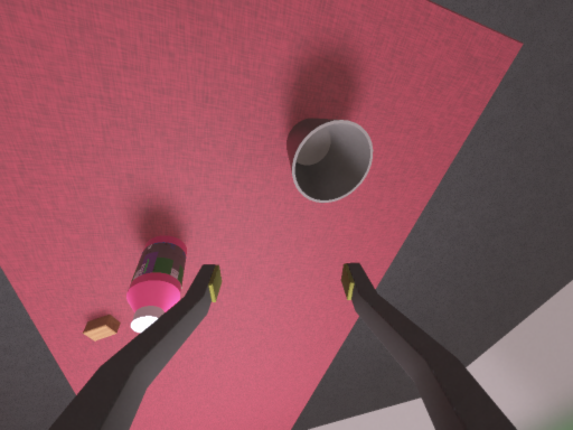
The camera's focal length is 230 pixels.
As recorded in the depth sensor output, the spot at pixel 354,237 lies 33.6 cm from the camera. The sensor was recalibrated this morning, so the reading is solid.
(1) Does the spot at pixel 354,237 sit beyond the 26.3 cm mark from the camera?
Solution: yes
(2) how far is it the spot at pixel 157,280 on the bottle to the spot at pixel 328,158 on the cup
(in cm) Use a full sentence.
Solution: The direct distance between the spot at pixel 157,280 on the bottle and the spot at pixel 328,158 on the cup works out to 20.3 cm.
